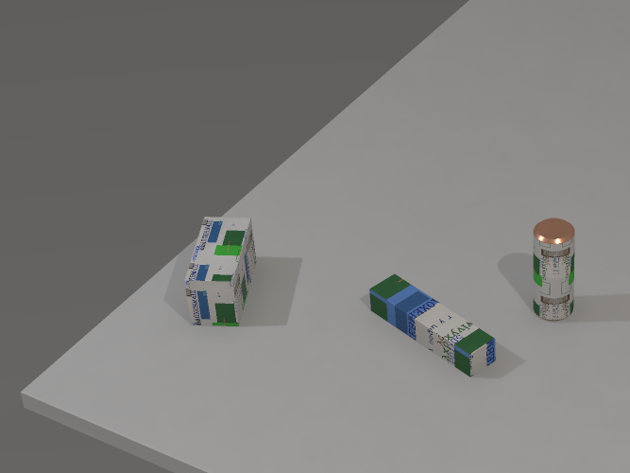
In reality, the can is 5 cm wide.
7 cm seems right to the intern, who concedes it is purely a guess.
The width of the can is 5 cm.
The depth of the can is 228 cm.
